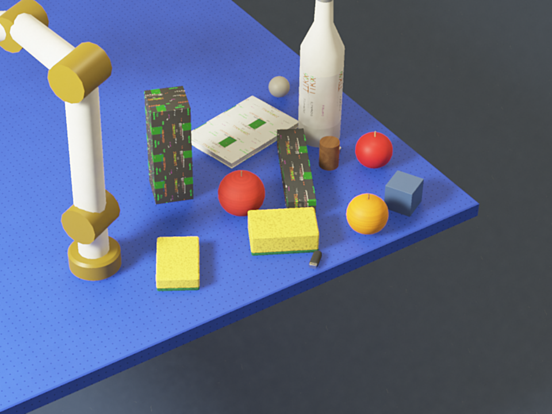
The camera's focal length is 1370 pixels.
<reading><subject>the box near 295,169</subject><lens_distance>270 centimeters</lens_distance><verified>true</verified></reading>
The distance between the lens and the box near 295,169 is 270 centimeters.
